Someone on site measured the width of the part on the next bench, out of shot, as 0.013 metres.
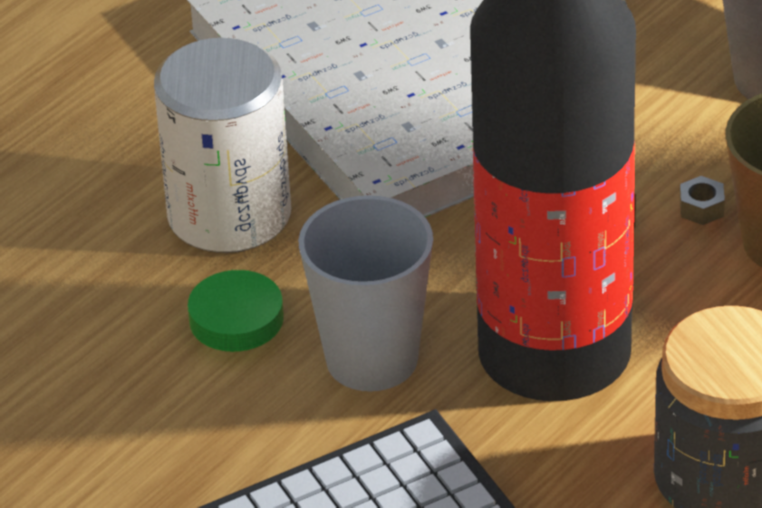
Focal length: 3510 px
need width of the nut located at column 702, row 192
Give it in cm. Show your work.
Depth ≈ 208.2 cm
Edge pixels: (680, 200), (724, 200)
Size in pixels = 724 − 680 = 44 px
Actual size = depth × size in pixels ÷ focal length = 208.2 × 44 ÷ 3510 = 2.6 cm
